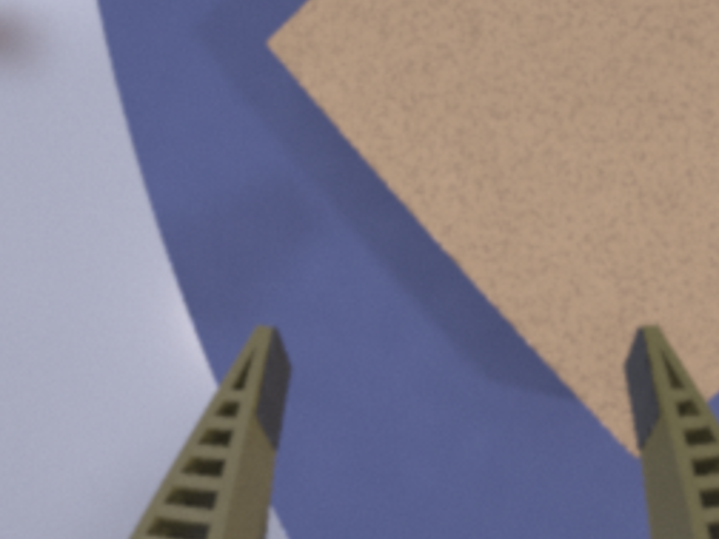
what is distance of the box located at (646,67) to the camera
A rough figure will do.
17 cm
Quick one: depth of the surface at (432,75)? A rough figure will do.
19 cm
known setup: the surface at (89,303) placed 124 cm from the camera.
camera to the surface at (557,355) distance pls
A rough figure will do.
19 cm
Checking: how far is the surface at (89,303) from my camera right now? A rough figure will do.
124 cm
